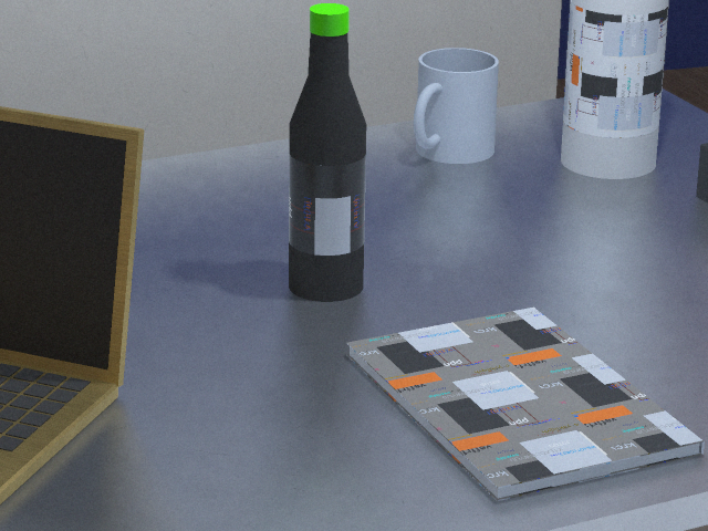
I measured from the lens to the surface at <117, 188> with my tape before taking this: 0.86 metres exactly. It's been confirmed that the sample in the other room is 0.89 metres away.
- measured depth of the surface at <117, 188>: 0.86 metres.
